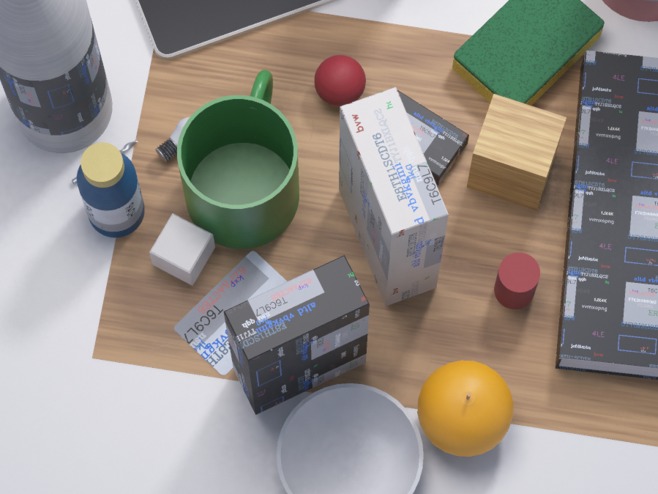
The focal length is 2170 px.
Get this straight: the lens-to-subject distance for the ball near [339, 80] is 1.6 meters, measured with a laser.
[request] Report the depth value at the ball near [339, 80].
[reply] Depth: 1.6 meters.
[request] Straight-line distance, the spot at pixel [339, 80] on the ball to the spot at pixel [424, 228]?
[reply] I get 0.2 meters.
